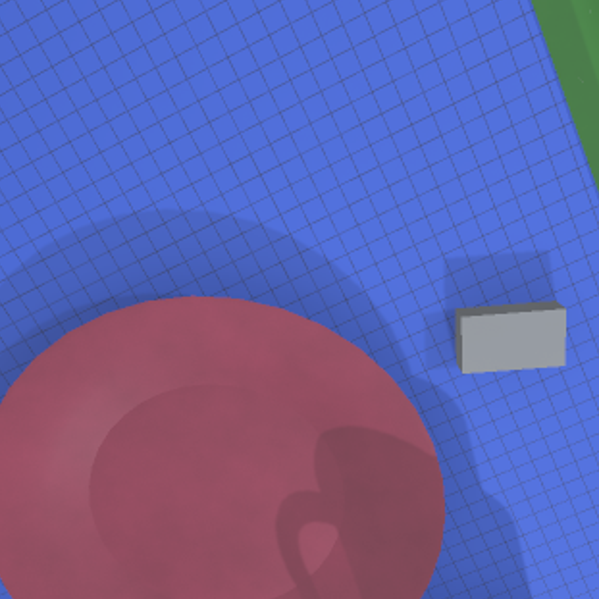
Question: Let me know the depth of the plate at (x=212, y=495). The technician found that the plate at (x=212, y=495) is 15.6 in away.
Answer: 15.6 in

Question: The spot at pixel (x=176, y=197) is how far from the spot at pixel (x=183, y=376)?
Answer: 4 in

